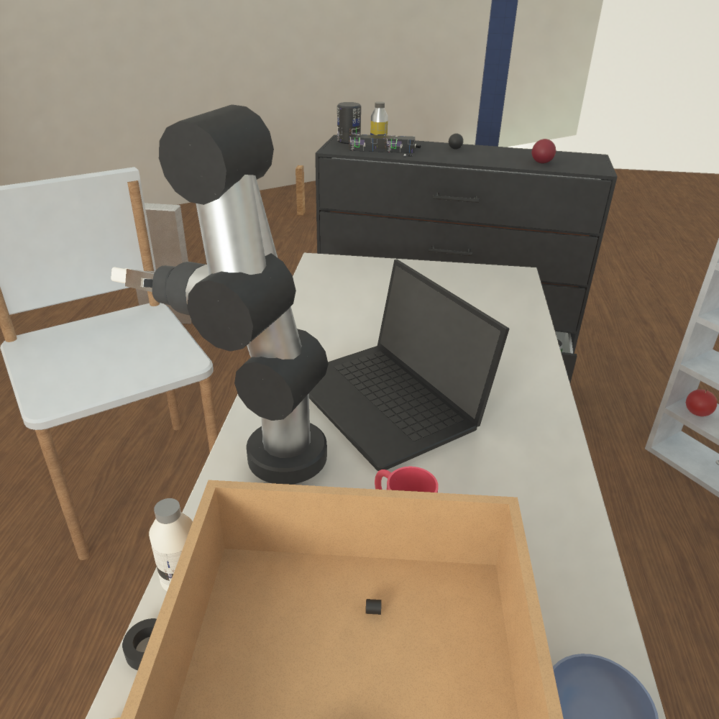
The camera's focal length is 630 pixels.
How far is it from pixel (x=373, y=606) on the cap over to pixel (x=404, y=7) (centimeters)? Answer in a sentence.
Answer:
They're about 417.6 centimeters apart.
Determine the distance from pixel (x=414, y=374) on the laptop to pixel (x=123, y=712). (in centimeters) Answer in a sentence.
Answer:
That's roughly 78.1 centimeters.
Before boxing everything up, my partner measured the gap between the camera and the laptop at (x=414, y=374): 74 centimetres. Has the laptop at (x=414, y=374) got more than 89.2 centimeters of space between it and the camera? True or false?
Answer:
false
